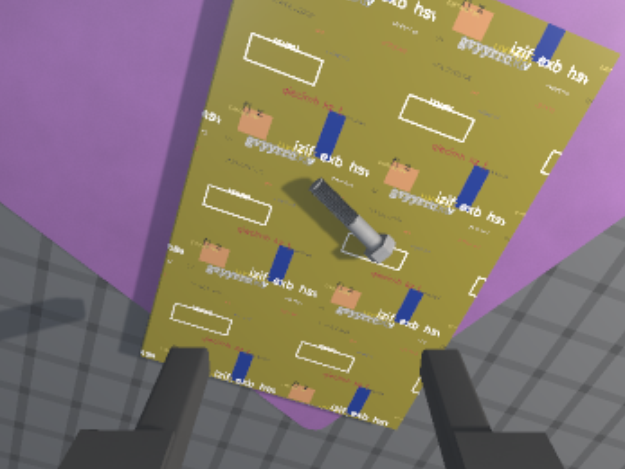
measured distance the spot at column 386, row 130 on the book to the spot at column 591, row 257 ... 12.3cm
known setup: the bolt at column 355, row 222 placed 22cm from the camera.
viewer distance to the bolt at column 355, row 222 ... 22cm
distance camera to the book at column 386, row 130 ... 21.2cm
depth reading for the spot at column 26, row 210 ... 24.6cm
